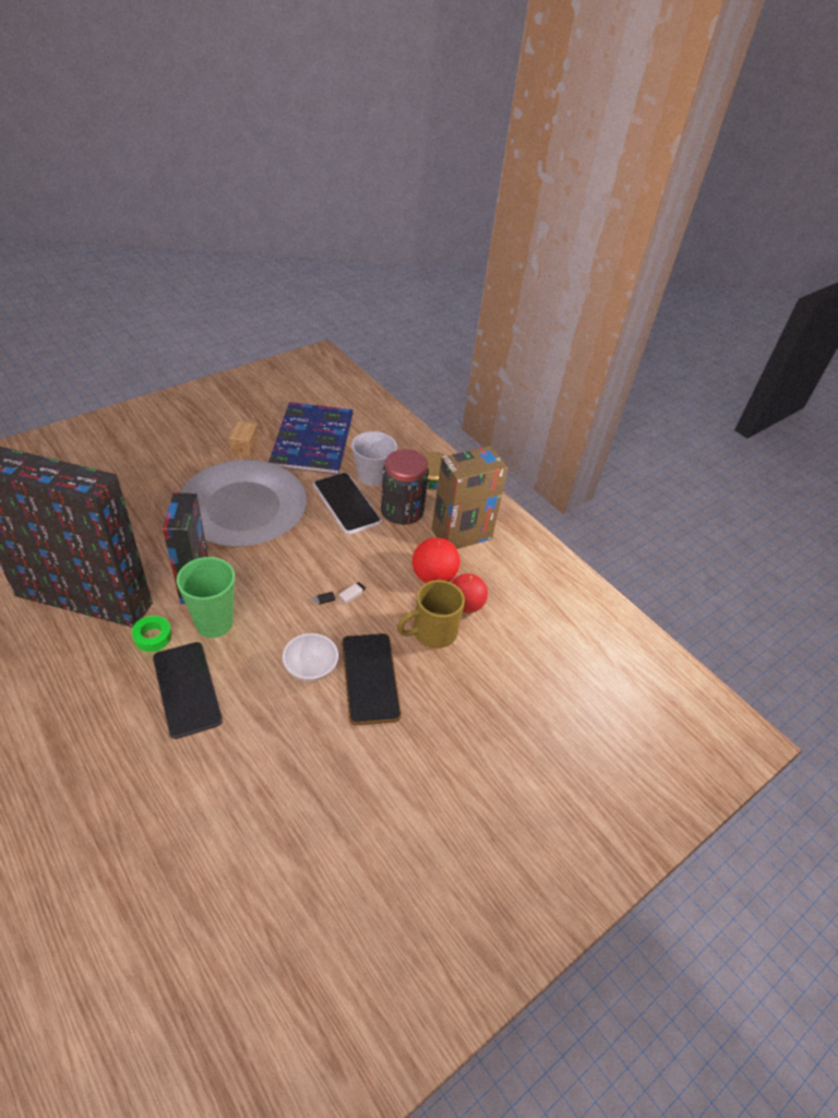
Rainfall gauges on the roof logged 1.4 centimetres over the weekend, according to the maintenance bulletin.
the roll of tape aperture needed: 6 centimetres.
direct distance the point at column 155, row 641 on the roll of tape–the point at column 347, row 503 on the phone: 44 centimetres.
